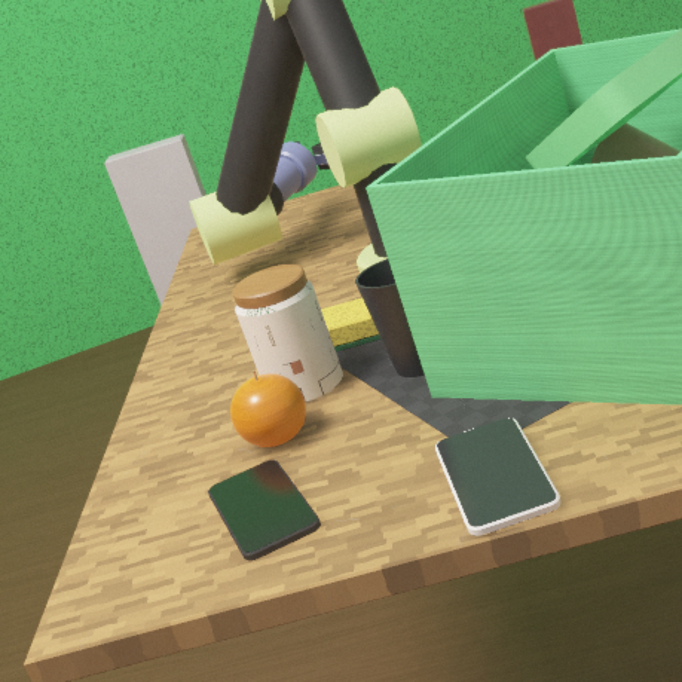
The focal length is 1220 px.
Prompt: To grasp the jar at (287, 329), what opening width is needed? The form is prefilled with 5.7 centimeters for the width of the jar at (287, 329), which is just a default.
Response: Width-wise, the jar at (287, 329) comes in at 7.9 centimeters.

